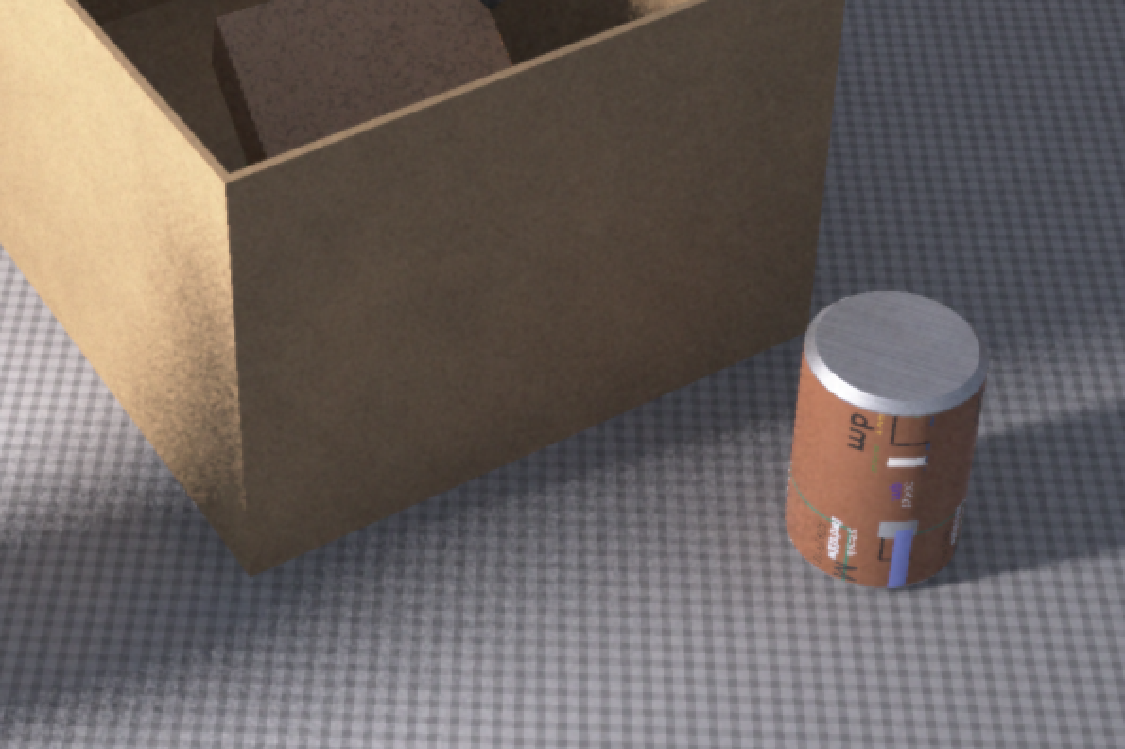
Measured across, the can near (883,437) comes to 73 mm.
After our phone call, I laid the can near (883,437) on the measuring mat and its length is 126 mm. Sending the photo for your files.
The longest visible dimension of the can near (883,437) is 126 mm.
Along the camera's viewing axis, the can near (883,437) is 1087 mm out.
